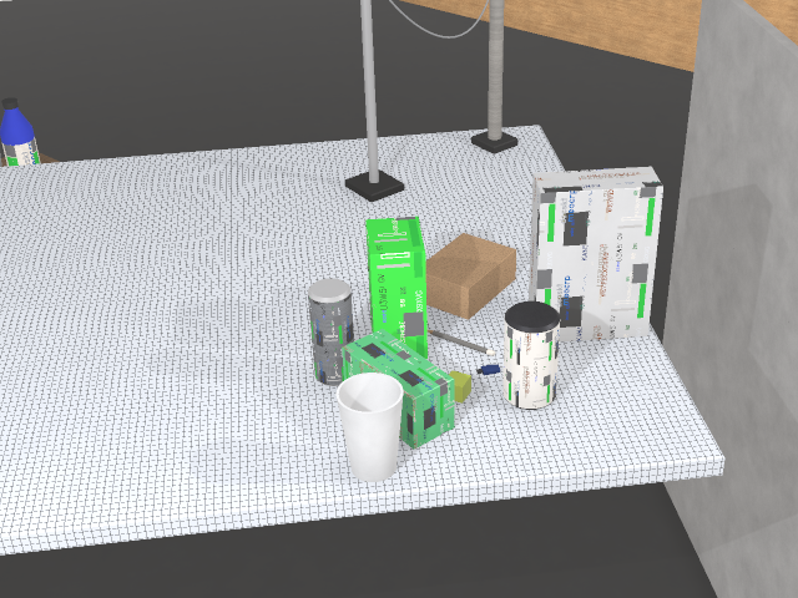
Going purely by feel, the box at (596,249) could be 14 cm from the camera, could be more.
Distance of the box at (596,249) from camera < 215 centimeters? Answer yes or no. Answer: yes
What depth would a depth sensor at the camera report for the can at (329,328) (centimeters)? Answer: approx. 140 centimeters
